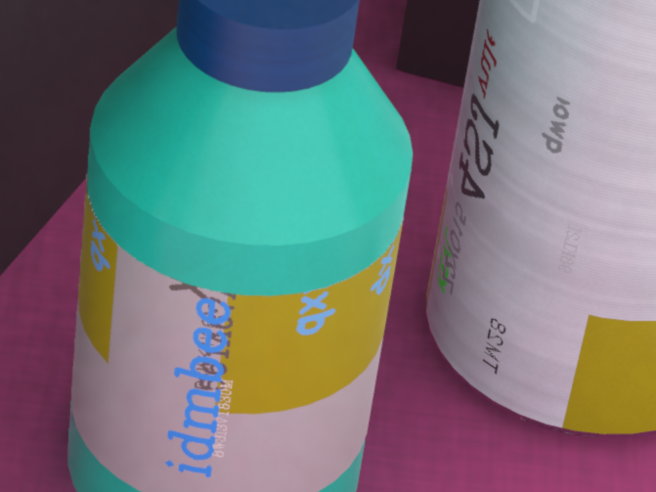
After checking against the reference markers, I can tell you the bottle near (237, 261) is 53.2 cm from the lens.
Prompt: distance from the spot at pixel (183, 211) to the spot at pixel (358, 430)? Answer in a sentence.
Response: A straight line from the spot at pixel (183, 211) to the spot at pixel (358, 430) would be 8.1 cm long.

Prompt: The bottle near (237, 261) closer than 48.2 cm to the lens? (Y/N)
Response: N

